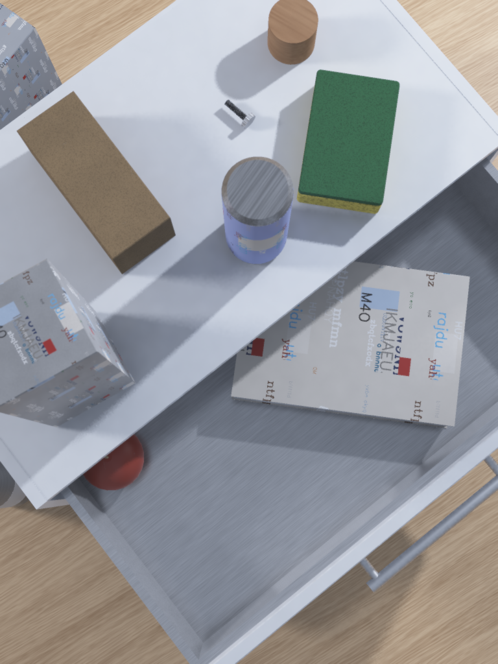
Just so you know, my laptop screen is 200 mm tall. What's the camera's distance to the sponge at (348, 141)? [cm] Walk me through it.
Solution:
True size ≈ 7.1 cm
Endpoints: (307, 135), (390, 148)
Size in pixels = √((390 - 307)² + (148 - 135)²) = 84 px
Focal length ≈ 960 px
Depth = focal length · true size / size in pixels = 960 · 7.1 / 84 = 81.1 cm
